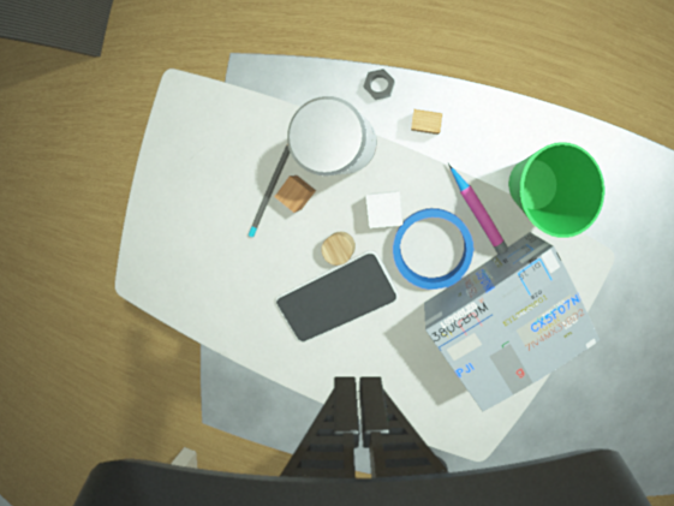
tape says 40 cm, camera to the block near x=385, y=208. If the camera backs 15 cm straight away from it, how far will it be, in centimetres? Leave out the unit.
55

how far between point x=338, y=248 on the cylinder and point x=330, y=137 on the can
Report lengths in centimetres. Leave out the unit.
14.3

